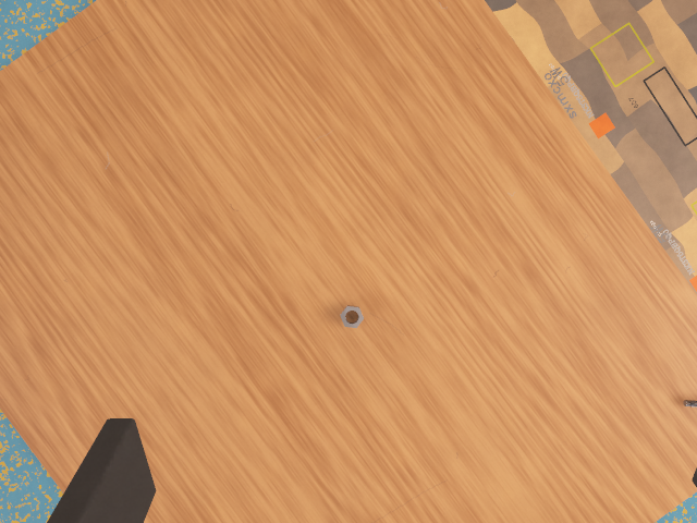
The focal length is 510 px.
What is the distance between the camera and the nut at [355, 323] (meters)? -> about 0.315 m
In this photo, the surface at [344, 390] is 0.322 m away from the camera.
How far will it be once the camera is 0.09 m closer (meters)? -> 0.232 m
